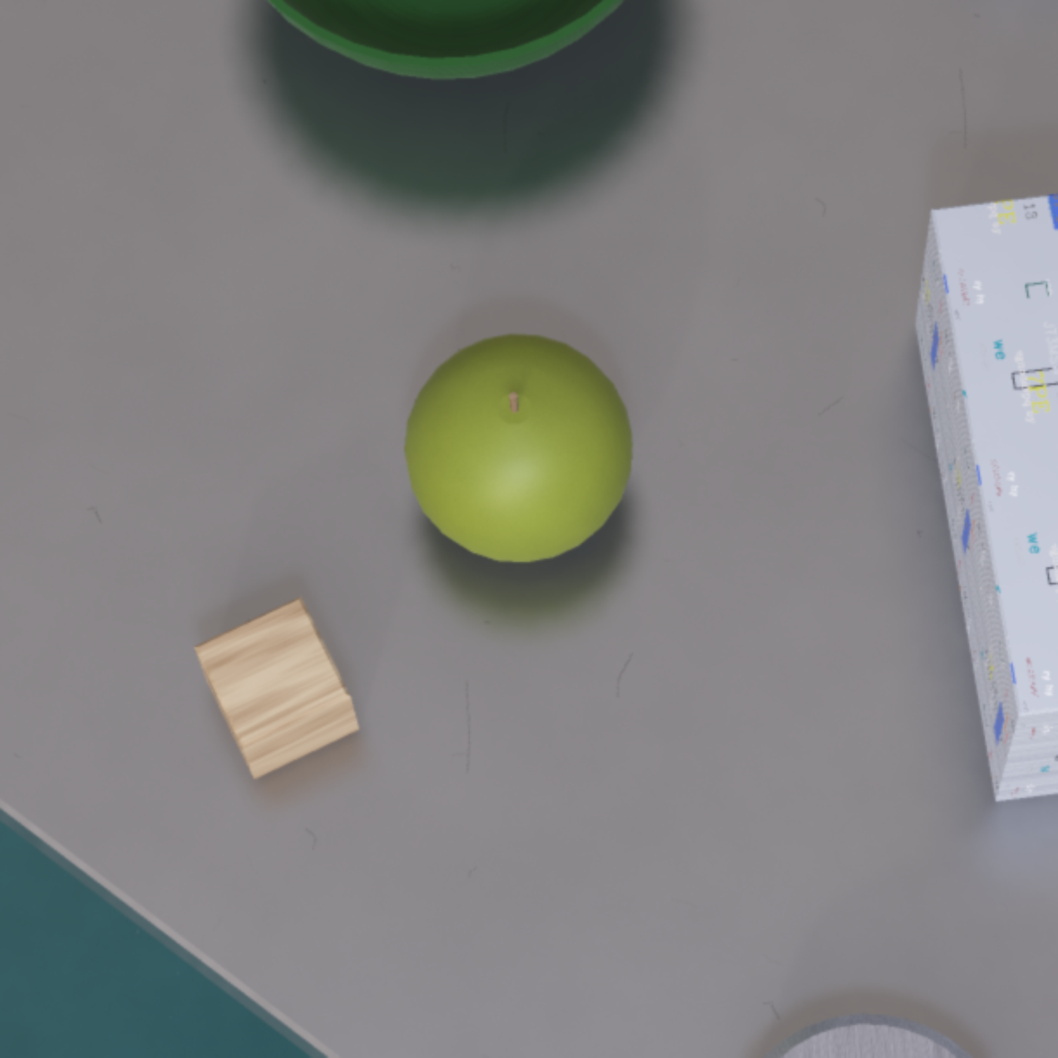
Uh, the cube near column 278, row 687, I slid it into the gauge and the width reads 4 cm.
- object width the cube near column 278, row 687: 4 cm
